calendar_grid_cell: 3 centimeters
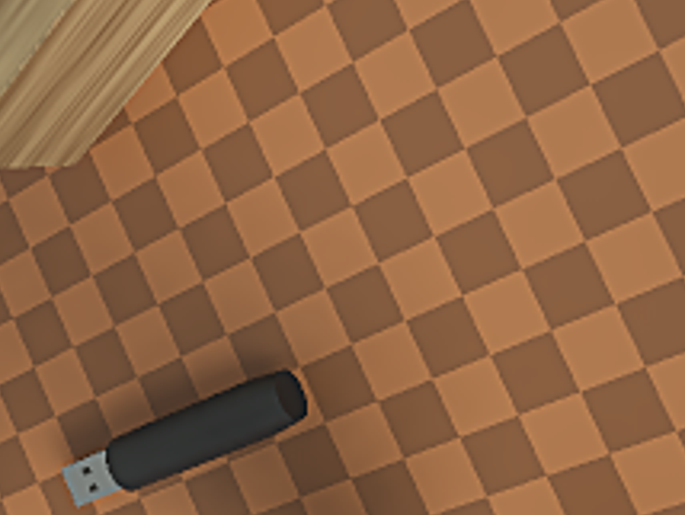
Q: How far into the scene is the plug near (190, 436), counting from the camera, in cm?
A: 18.7
